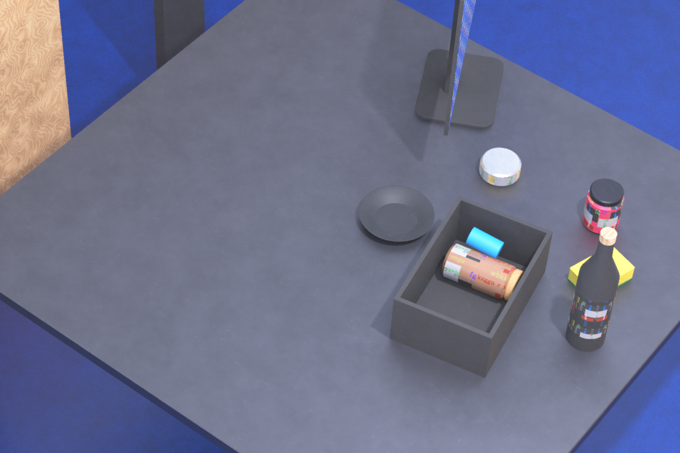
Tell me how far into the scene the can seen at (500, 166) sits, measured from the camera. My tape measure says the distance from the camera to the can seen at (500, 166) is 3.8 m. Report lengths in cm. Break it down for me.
Depth = 380.0 cm (your figure)
So the depth is 380.0 cm.
